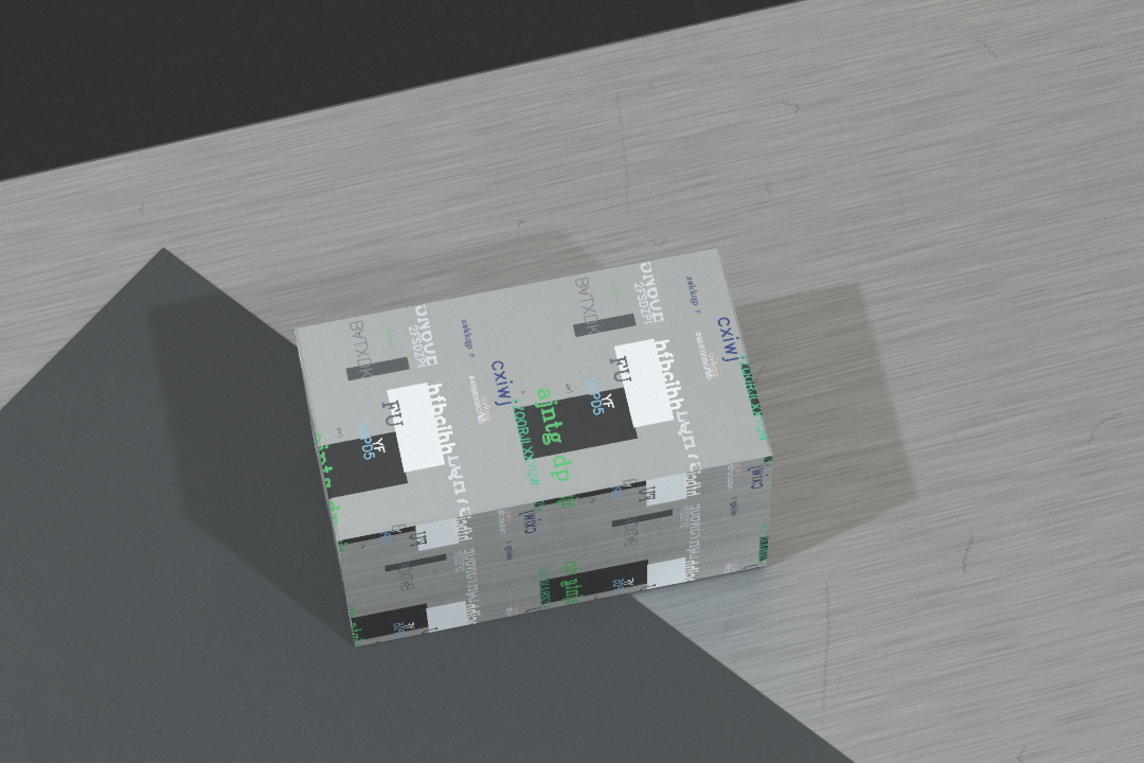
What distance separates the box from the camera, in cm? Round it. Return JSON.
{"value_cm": 111}
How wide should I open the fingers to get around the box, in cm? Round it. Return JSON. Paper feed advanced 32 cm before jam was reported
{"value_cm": 12}
